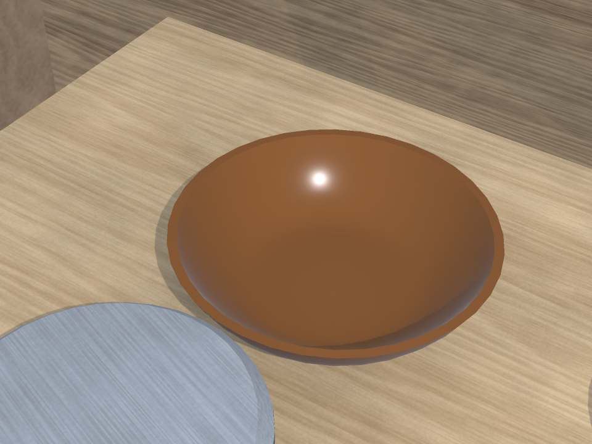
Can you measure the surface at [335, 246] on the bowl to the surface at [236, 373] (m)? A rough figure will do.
0.09
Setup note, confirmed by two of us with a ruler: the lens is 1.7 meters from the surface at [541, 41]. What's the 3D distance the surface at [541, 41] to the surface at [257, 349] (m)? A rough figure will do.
1.51
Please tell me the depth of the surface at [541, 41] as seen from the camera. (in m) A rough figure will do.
1.7
